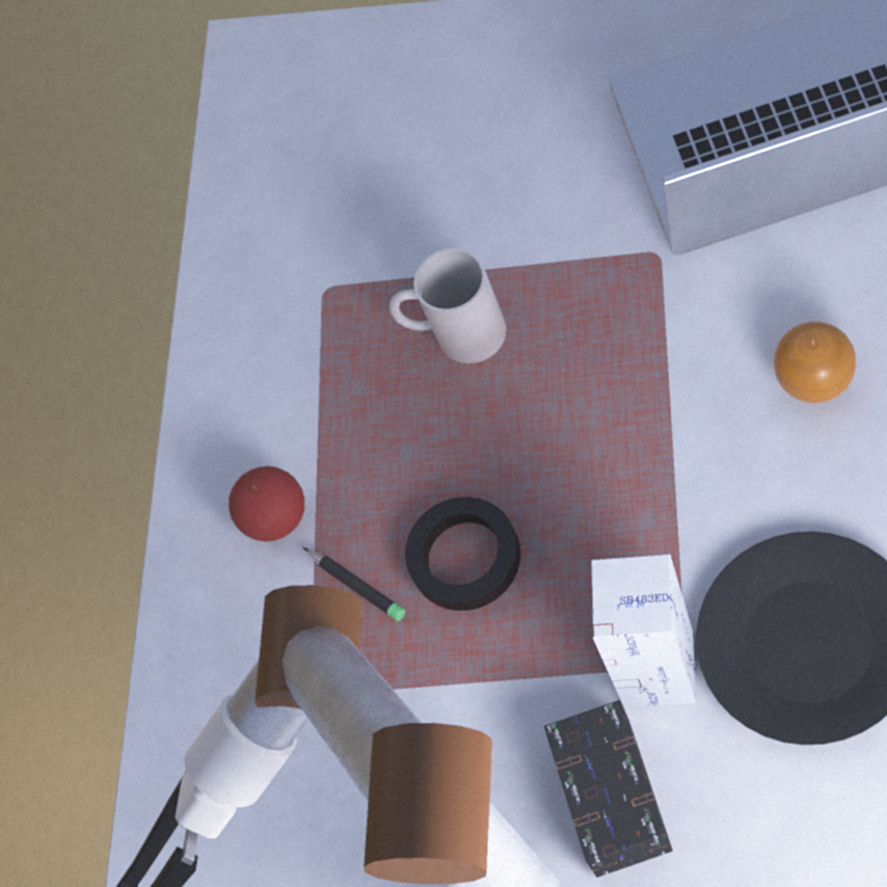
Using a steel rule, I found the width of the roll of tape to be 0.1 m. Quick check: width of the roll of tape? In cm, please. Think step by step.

True size ≈ 10.0 cm (as stated)
There's nothing to calculate: the width is 10.0 cm.
